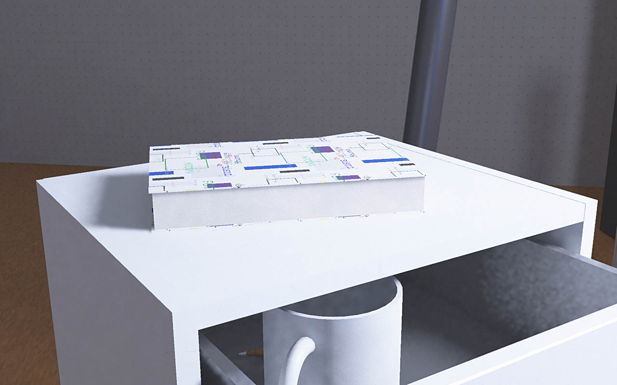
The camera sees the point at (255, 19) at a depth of 4339 mm.
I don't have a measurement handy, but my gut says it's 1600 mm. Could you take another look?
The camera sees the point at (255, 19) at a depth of 4339 mm.
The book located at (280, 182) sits 472 mm from the camera.
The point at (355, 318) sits 407 mm from the camera.
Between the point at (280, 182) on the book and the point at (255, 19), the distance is 4011 mm.
